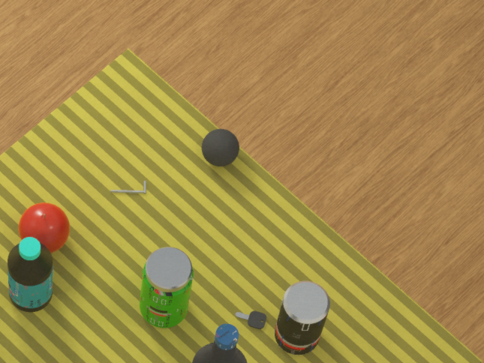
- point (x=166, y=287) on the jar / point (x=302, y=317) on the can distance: 0.2 m.
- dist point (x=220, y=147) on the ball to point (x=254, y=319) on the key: 0.3 m.
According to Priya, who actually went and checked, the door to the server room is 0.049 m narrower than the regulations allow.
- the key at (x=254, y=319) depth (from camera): 2.8 m.
